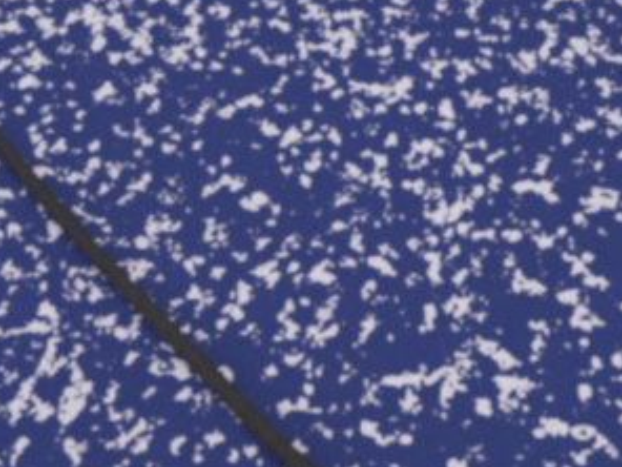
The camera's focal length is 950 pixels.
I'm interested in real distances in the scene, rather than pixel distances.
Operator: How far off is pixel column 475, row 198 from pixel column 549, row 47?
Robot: Estimated: 69 millimetres.
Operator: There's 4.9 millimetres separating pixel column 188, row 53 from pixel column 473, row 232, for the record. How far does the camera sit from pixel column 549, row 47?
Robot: Roughly 333 millimetres from the viewpoint.
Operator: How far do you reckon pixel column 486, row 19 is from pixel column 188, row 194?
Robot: The distance is about 124 millimetres.
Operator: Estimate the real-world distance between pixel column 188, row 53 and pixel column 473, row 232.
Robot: I think there's been a mix-up: it looks like 127 millimetres, not 4.9 millimetres.
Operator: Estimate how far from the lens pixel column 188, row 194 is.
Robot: Its depth is about 314 millimetres.
